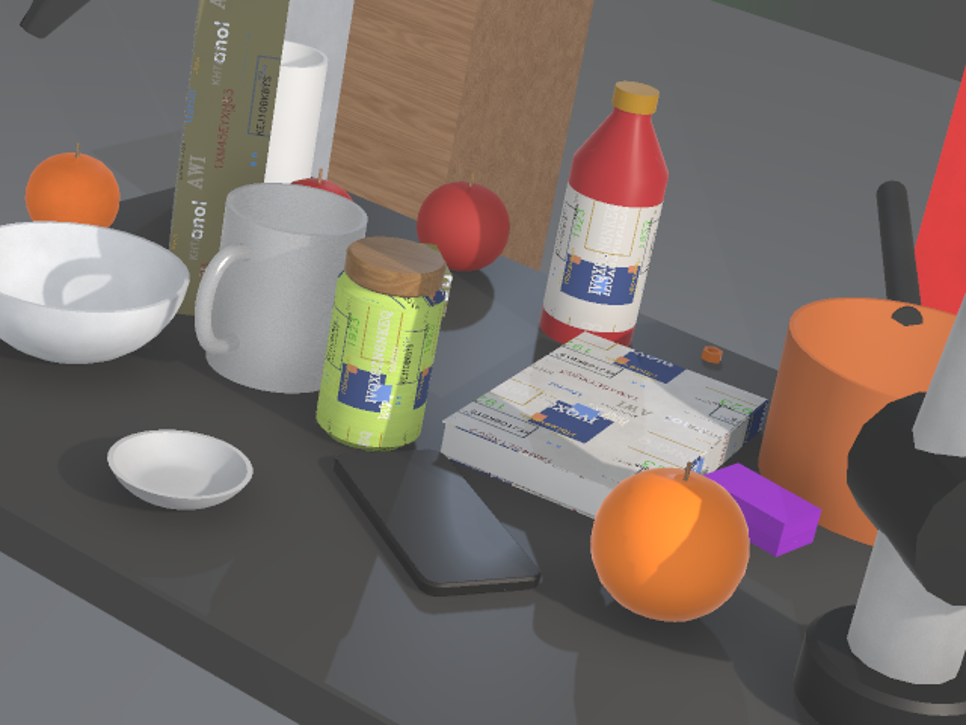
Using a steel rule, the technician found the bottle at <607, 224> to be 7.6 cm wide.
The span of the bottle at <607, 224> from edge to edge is 7.6 cm.
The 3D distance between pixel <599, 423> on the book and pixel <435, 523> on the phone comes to 19.4 cm.
